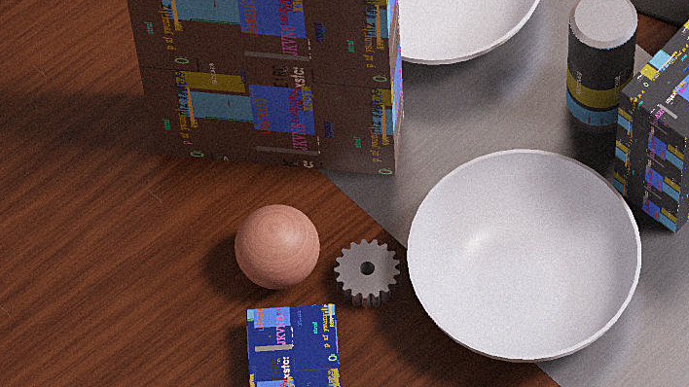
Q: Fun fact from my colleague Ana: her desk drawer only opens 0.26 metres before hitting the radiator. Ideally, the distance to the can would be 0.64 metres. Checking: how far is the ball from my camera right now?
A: 2.56 metres
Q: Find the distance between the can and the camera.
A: 2.57 metres
